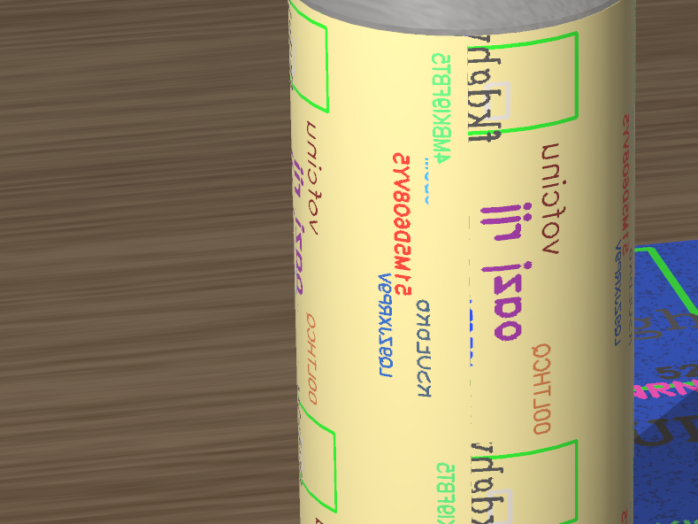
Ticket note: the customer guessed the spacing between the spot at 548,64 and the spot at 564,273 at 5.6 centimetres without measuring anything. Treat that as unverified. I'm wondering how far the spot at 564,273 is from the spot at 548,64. 3.5 centimetres
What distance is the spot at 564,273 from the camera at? 76 centimetres
